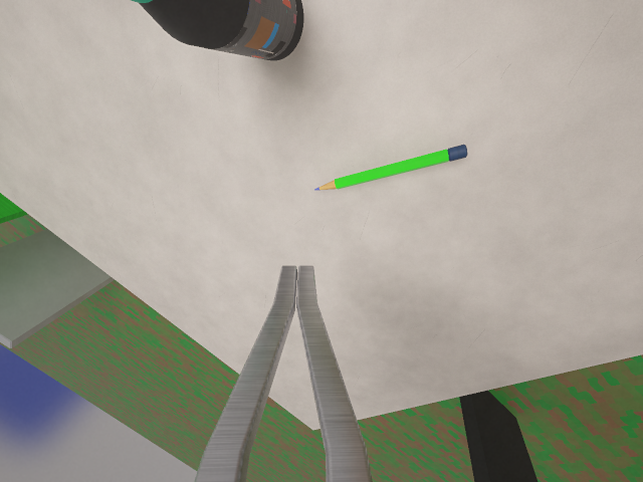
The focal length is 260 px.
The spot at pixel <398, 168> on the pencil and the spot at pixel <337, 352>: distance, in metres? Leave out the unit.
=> 0.27
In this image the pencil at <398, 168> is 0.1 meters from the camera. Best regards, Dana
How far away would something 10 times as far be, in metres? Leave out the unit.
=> 1
